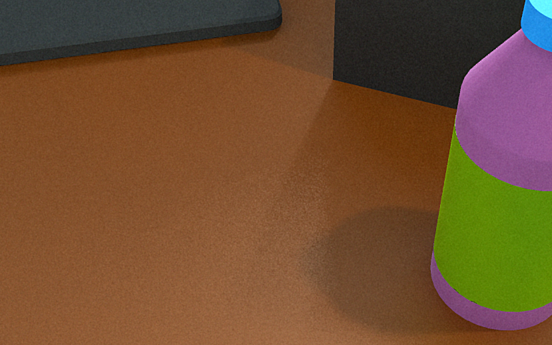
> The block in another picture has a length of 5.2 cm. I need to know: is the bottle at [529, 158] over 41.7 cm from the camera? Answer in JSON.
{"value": false}
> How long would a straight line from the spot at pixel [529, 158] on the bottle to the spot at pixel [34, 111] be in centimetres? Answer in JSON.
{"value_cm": 29.4}
